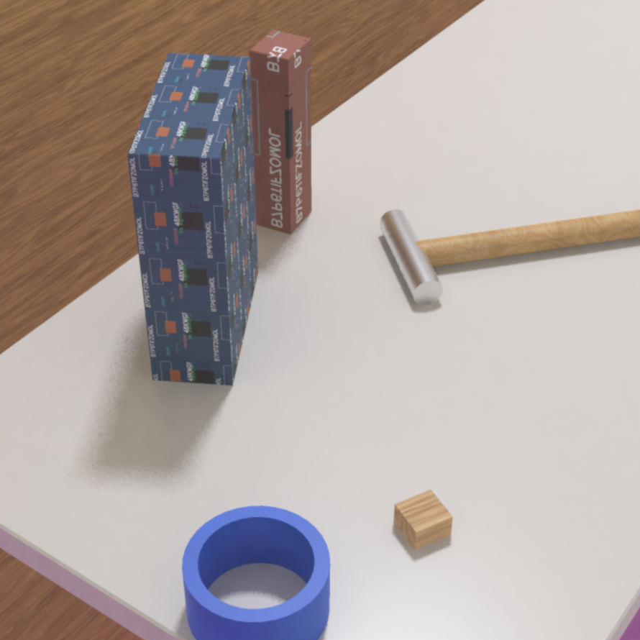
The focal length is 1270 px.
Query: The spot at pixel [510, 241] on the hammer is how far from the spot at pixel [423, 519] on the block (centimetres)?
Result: Roughly 34.3 cm
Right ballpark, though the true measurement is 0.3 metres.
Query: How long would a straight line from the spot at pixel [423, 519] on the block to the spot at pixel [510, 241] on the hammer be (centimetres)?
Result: 30 cm
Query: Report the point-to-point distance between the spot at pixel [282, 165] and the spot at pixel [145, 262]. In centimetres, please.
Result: Roughly 20.2 cm
